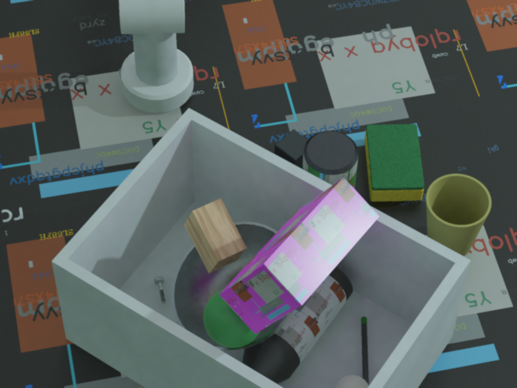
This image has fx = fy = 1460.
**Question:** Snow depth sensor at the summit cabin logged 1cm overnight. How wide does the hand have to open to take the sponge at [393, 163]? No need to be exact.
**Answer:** roughly 7cm

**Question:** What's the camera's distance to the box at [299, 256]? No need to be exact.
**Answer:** roughly 152cm

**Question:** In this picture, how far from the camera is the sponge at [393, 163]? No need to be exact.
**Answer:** roughly 185cm

